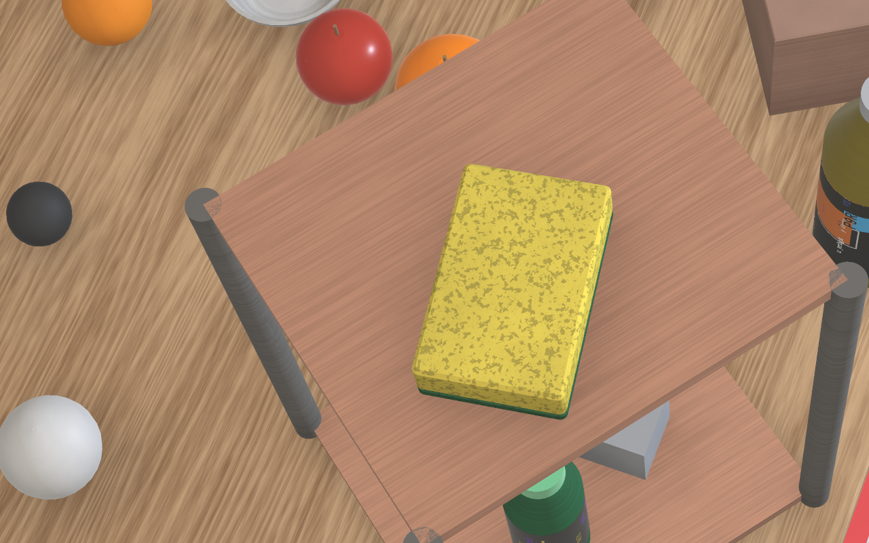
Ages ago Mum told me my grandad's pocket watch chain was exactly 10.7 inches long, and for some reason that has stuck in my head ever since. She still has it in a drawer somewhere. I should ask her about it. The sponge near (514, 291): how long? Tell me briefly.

Estimated 4.4 inches.

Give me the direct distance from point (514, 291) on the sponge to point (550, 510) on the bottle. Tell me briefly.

I get 9.1 inches.

